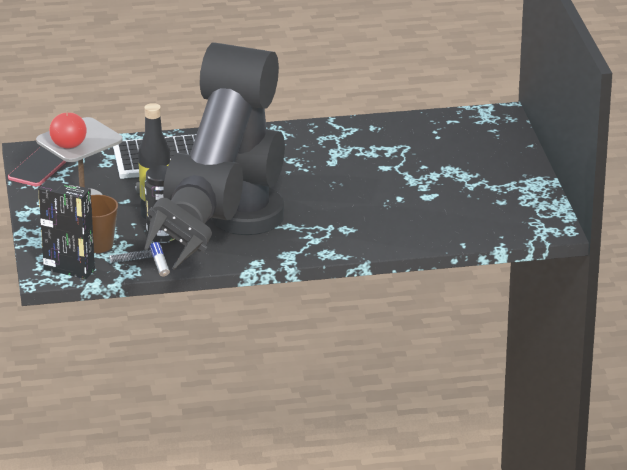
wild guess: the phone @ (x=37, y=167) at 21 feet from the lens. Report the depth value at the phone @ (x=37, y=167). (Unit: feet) 16.5
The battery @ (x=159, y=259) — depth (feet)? 14.6
